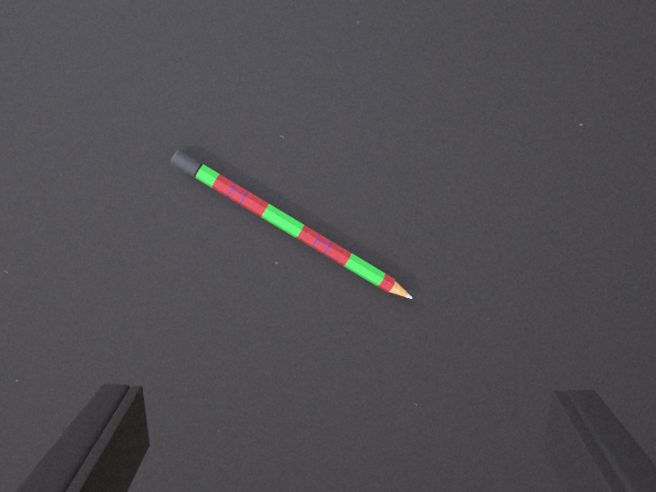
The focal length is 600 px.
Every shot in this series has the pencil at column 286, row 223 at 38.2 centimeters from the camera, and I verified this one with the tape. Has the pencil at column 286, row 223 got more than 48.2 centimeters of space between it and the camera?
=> no
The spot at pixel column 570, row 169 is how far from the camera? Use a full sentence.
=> The depth of the spot at pixel column 570, row 169 is 37.7 centimeters.
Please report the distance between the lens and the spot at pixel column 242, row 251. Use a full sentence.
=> The spot at pixel column 242, row 251 sits 39.9 centimeters from the camera.
